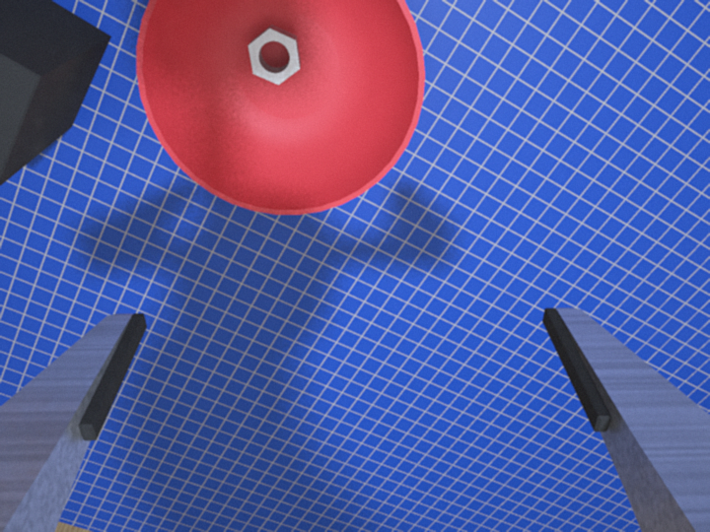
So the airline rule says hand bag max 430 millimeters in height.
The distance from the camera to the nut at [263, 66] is 331 millimeters.
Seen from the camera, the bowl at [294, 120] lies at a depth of 357 millimeters.
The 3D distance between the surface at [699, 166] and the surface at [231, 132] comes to 294 millimeters.
